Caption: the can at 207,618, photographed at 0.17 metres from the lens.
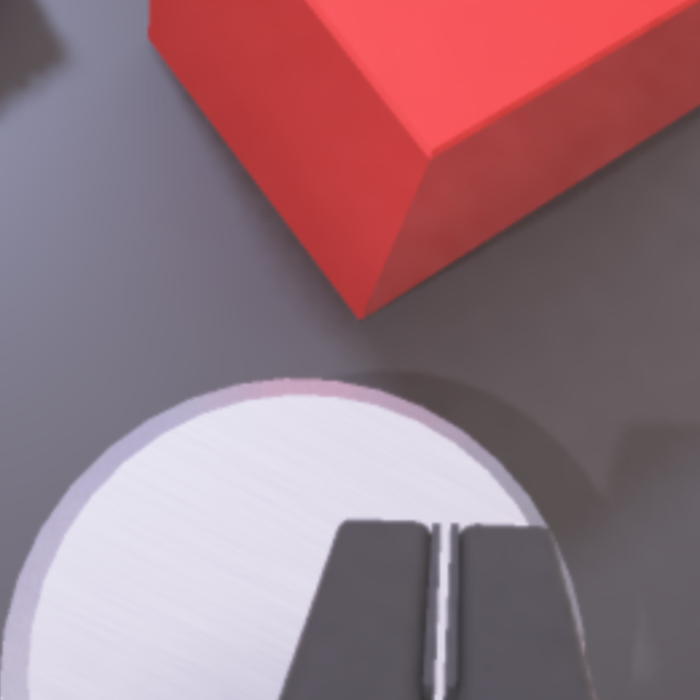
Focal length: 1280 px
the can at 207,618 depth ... 0.17 metres.
